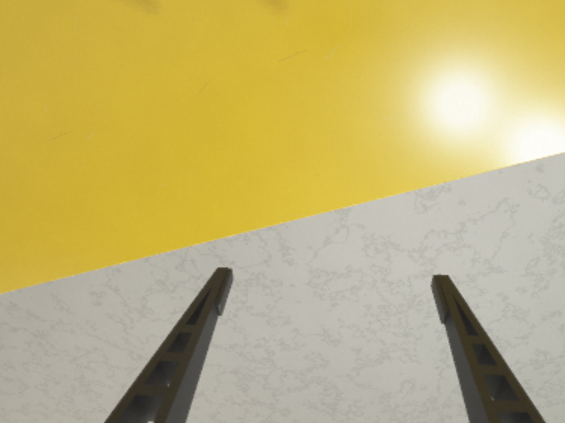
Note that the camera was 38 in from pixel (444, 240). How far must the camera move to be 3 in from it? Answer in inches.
35

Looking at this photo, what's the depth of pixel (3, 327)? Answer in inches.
54.3

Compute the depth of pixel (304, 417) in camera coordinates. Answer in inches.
60.1

